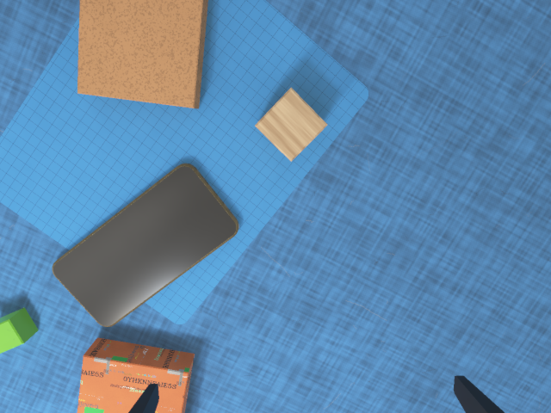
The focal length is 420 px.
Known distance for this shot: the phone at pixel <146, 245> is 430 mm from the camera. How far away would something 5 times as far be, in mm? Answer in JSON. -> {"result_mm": 2150}
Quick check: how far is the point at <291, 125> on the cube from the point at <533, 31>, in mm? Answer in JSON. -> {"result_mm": 256}
